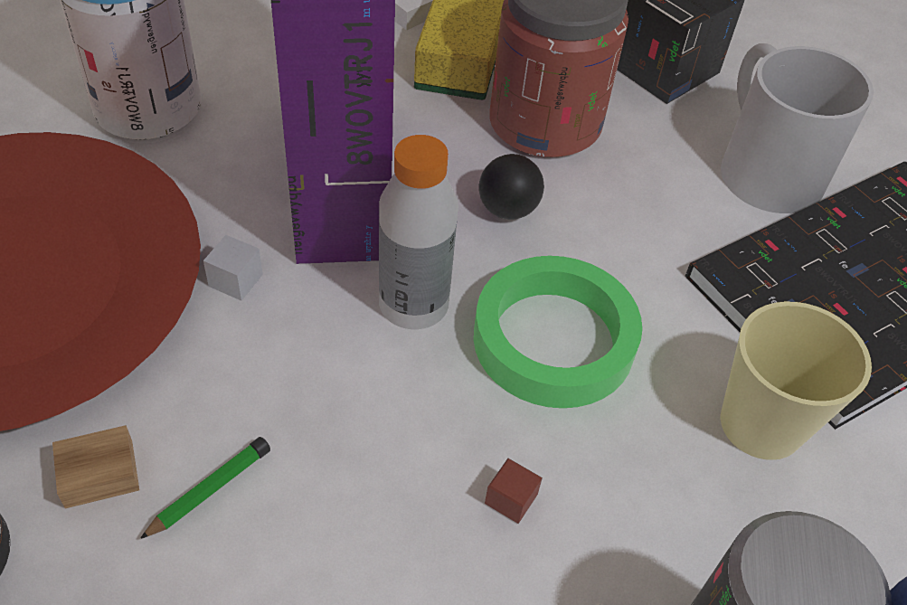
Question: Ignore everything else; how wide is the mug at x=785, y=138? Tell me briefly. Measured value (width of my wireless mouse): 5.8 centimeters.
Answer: The width of the mug at x=785, y=138 is 7.4 centimeters.

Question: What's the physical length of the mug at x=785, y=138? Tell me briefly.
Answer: The span of the mug at x=785, y=138 along its longest direction is 11.6 centimeters.

